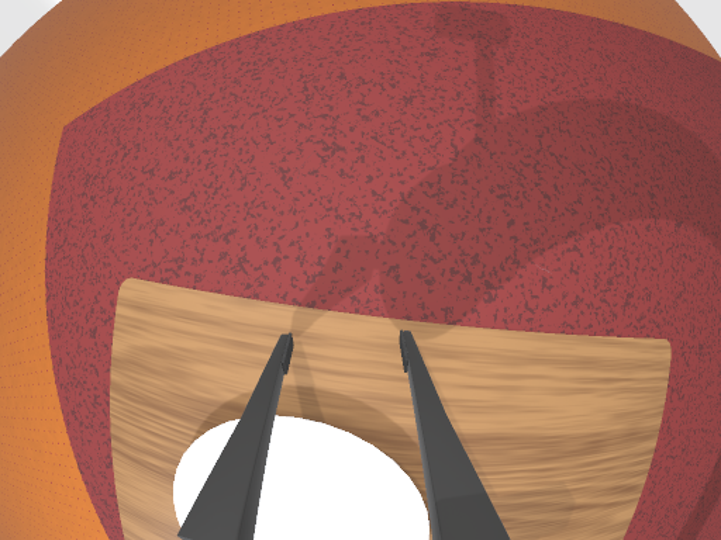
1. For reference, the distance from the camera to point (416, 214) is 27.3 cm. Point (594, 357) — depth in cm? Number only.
24.5
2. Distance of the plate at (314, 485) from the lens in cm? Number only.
23
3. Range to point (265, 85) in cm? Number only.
30.3
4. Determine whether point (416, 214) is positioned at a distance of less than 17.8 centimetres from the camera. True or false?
False
